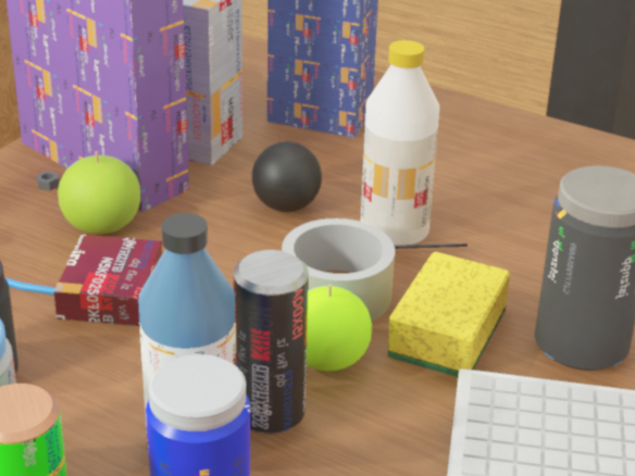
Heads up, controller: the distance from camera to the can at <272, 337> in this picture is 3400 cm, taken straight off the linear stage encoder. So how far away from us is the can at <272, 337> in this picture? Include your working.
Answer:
3400 cm can't be right, so I'll go by the picture.
Real size ≈ 13.9 cm
Opposite edges: (270, 250), (270, 434)
Apparent size = 434 - 250 = 184 px
Focal length ≈ 1270 px
Distance = focal length × real size / apparent size = 1270 × 13.9 / 184 = 95.9 cm
